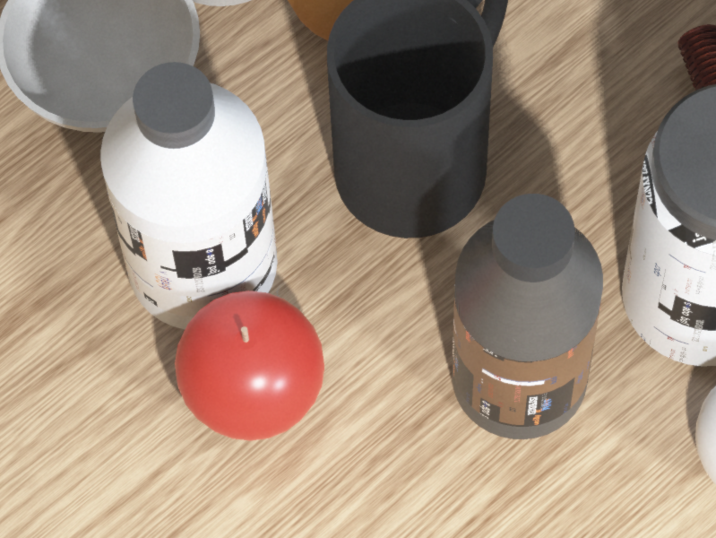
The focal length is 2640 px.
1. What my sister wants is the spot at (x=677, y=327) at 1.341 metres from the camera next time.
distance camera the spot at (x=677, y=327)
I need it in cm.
106.1 cm.
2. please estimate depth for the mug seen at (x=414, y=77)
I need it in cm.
112.2 cm.
